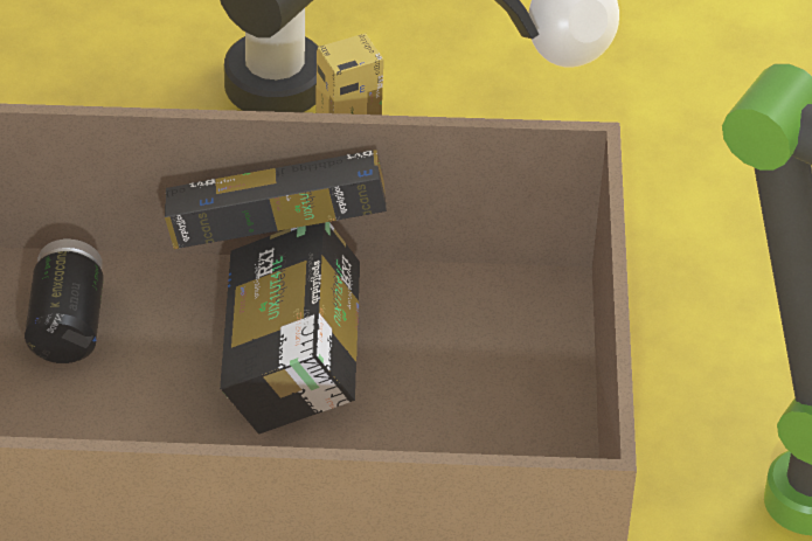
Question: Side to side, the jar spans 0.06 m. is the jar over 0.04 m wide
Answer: Yes.

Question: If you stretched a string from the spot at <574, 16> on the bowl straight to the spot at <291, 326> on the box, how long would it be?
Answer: It comes to 0.35 m.

